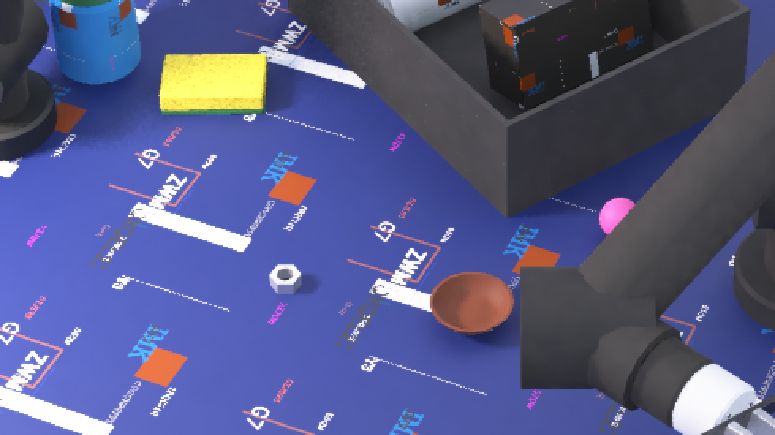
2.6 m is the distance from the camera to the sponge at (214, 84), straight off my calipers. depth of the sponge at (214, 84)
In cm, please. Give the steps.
Distance from the camera ≈ 260.0 cm (given)
No estimate is needed, so the answer is 260.0 cm.
